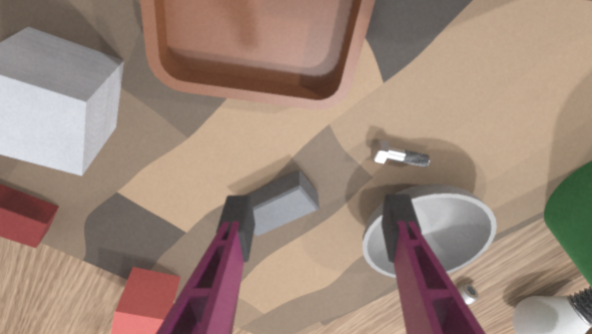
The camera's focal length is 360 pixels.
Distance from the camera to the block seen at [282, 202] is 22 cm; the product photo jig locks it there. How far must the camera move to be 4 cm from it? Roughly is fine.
18 cm.

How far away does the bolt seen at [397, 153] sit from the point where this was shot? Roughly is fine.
21 cm.

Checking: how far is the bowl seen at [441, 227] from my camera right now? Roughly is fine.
26 cm.

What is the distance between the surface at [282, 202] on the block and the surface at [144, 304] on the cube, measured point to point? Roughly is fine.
14 cm.

